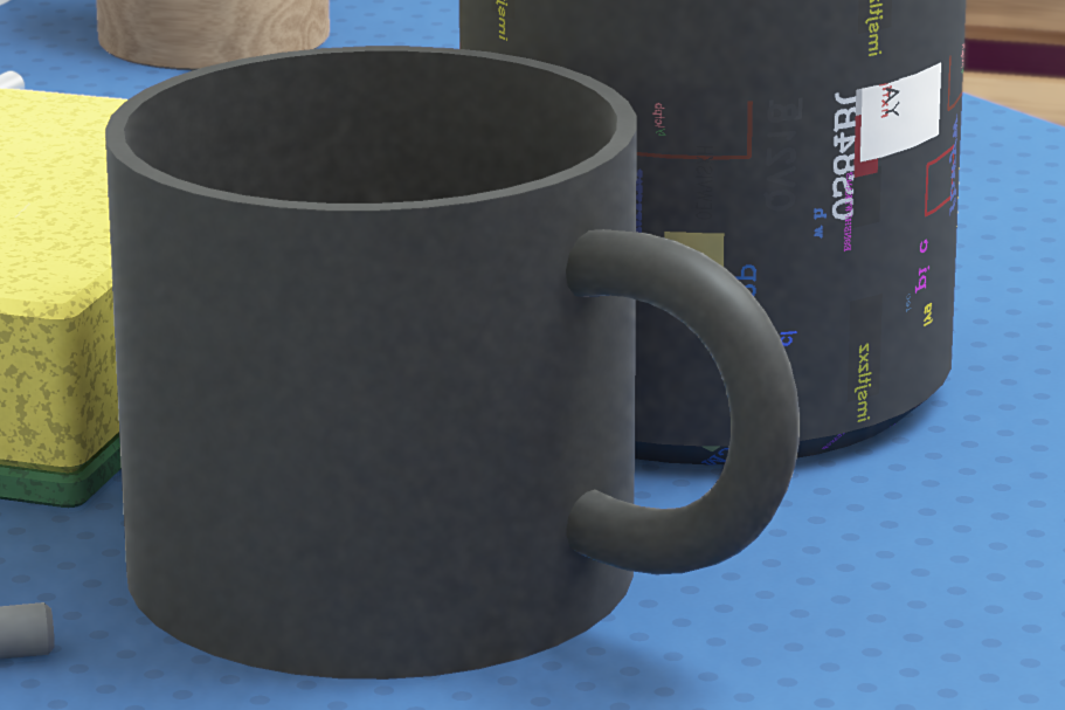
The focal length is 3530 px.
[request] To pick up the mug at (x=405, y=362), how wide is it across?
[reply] 10.5 centimeters
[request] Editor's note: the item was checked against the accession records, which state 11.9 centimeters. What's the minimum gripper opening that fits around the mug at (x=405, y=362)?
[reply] 11.9 centimeters
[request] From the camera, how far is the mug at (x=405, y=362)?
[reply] 58.8 centimeters
